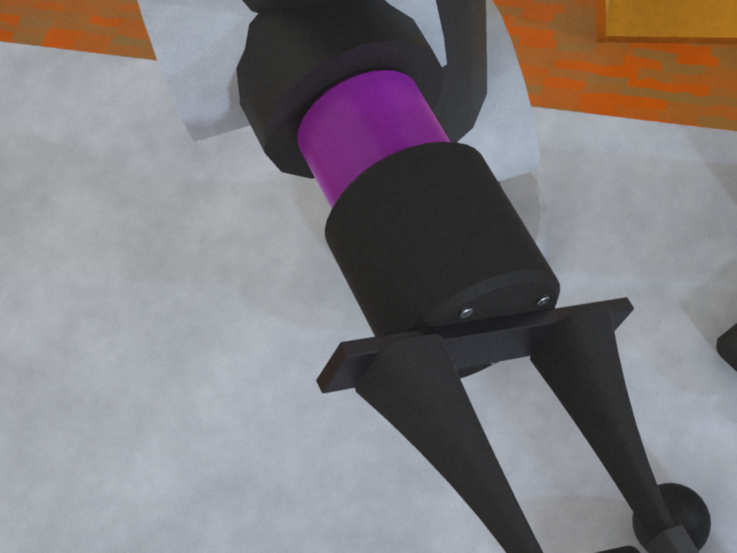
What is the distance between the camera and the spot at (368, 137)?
18.5 in
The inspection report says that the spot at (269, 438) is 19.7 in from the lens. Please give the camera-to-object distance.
19.7 in
